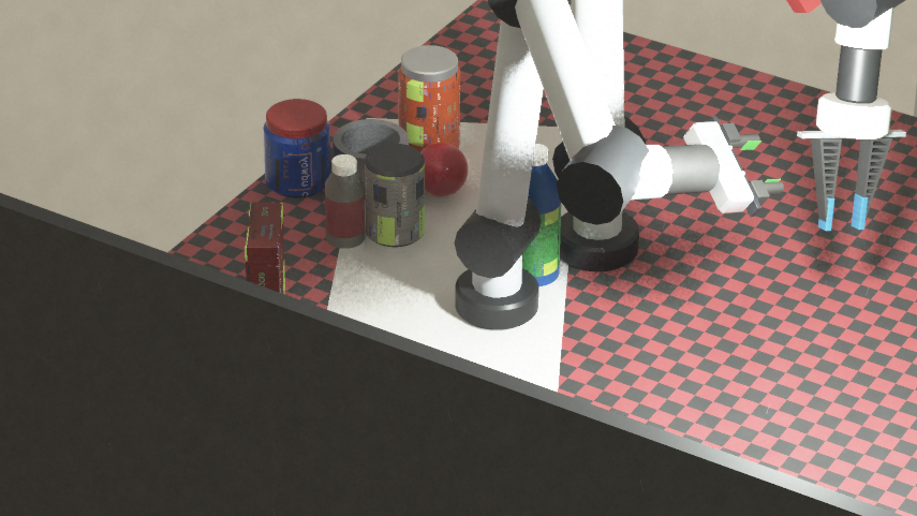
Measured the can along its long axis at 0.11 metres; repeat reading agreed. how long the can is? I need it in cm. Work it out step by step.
True span ≈ 11.0 cm (your figure)
No estimate is needed, so the answer is 11.0 cm.
